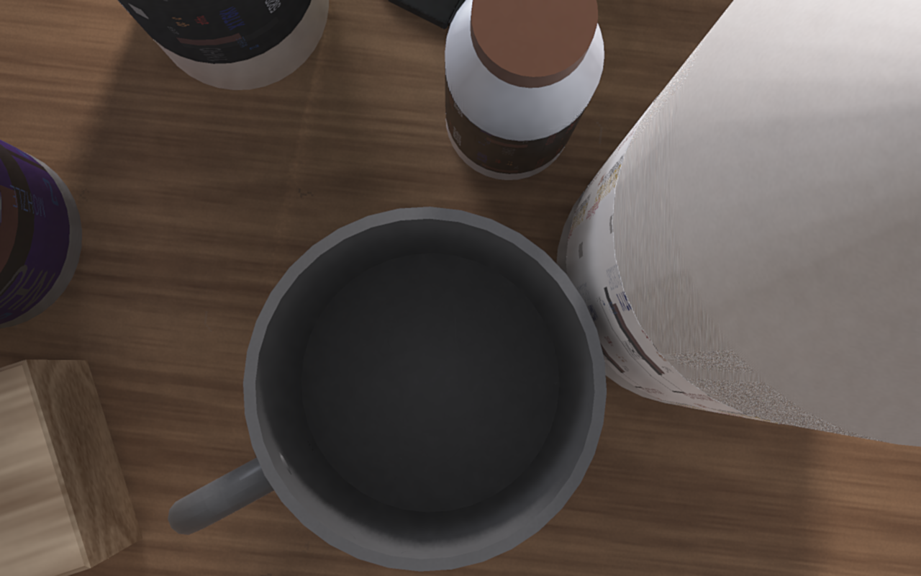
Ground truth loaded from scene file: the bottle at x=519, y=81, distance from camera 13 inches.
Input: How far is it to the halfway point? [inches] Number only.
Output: 6.5
